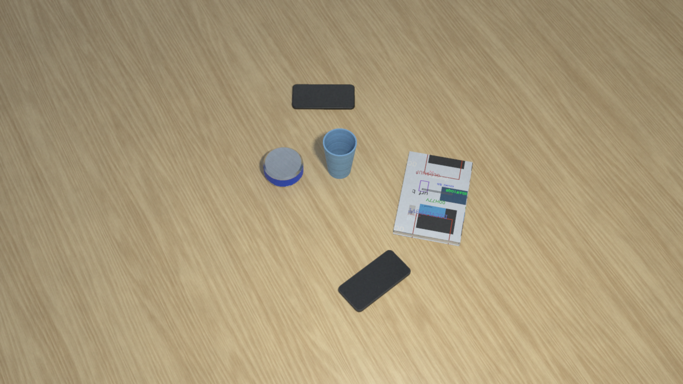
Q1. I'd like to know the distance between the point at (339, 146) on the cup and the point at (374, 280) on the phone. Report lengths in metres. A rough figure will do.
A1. 0.3m.

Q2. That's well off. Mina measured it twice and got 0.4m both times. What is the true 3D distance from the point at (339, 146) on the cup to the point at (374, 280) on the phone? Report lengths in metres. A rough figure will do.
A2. 0.4m.

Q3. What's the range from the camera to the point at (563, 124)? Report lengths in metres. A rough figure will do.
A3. 2.7m.

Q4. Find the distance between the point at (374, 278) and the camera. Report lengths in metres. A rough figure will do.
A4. 2.4m.

